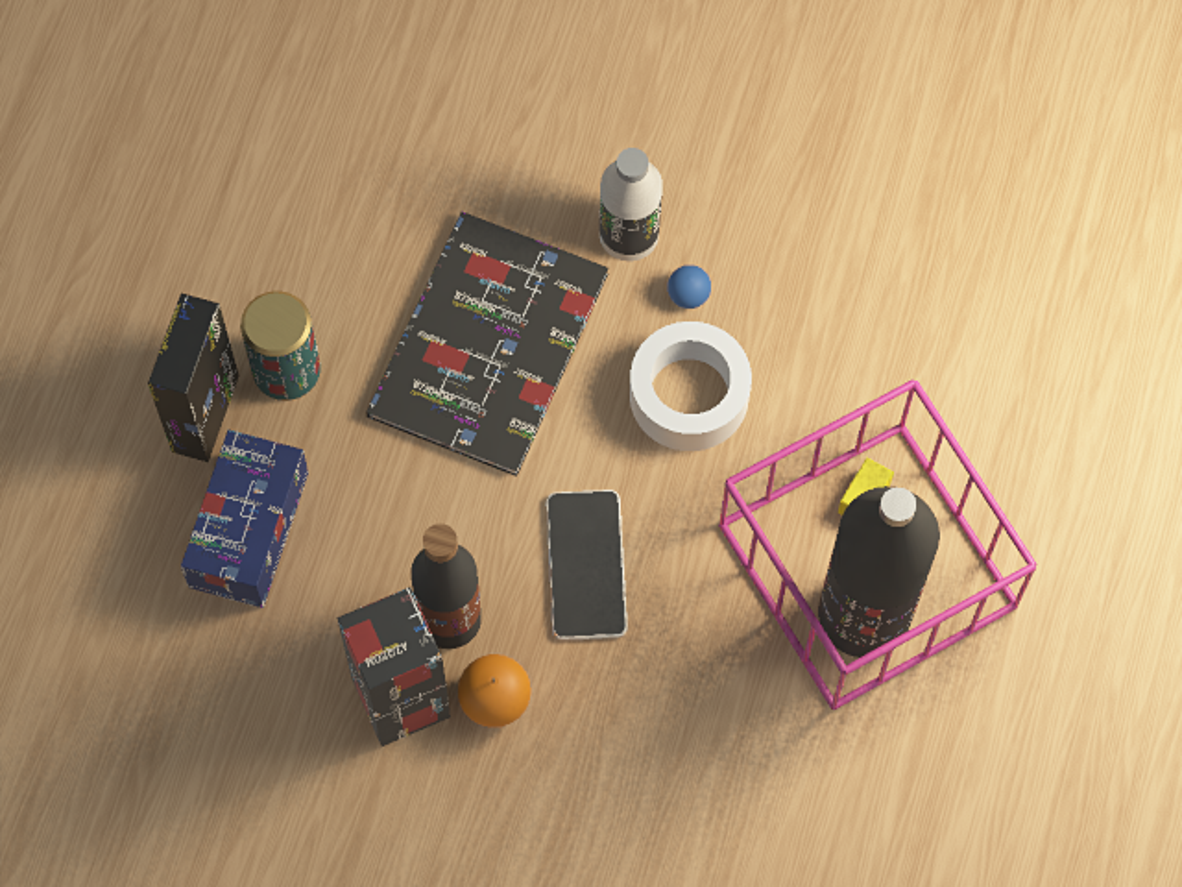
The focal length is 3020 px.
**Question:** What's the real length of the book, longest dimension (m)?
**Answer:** Roughly 0.23m.

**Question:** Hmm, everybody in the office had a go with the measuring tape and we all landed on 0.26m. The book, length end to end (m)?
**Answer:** 0.26m.

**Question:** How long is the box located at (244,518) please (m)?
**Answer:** Roughly 0.17m.

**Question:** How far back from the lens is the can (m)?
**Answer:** Roughly 3.14m.

